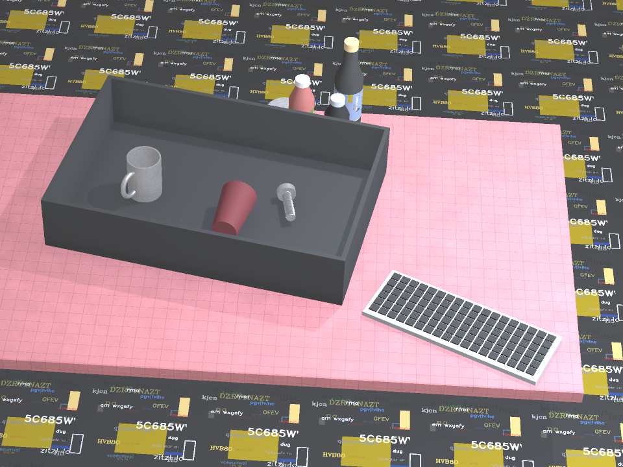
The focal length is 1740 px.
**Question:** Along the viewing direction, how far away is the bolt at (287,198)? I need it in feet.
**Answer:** 11.5 feet

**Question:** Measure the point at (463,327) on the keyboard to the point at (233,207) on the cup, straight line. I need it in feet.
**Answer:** 1.7 feet

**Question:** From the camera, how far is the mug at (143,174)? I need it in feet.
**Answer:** 11.4 feet

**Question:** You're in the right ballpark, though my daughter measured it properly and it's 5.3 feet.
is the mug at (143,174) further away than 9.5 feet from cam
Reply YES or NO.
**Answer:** NO

